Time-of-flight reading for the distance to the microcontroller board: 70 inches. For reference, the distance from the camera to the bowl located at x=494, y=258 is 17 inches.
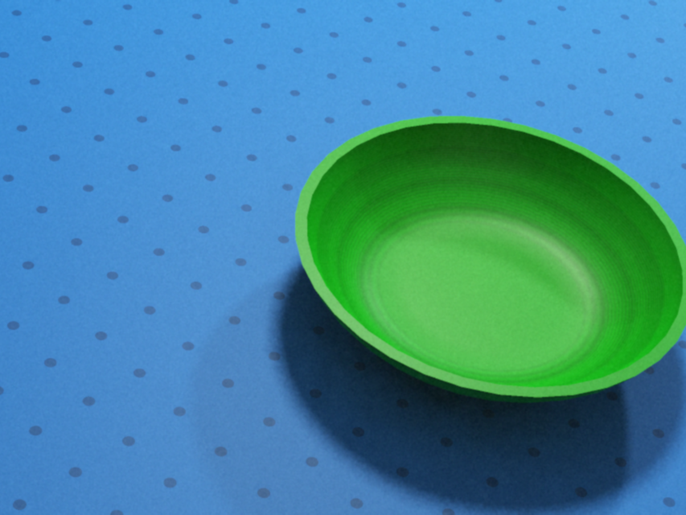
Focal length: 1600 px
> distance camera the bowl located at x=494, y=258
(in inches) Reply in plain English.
The depth is 17 inches.
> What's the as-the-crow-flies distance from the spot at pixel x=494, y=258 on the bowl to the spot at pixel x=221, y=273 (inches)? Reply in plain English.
It comes to 2.9 inches.
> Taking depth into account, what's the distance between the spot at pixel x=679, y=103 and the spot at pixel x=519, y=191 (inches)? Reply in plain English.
I get 3.4 inches.
